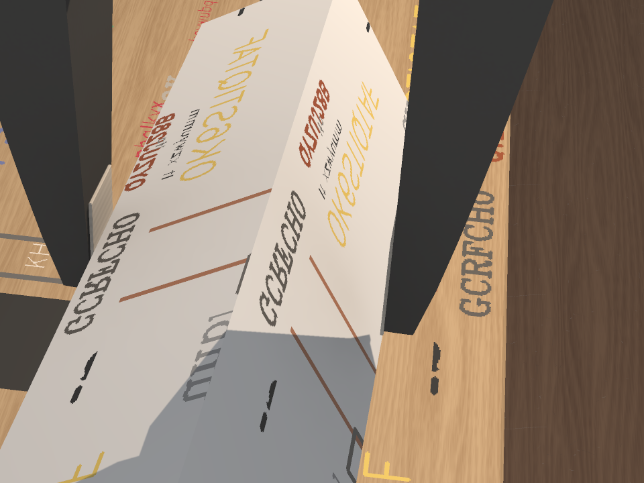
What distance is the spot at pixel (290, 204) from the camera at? 27 cm
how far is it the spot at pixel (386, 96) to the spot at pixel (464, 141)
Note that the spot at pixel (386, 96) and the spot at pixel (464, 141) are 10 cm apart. 10 cm
